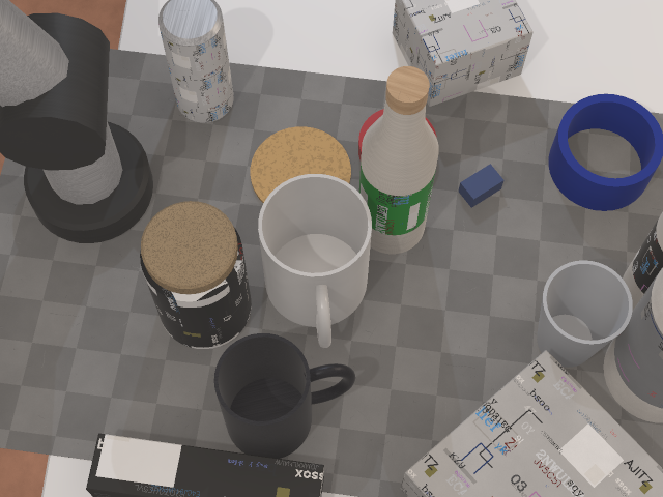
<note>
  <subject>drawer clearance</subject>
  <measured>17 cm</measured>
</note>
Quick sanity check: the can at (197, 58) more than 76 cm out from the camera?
Yes
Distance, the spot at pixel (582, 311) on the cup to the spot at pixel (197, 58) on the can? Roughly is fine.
39 cm
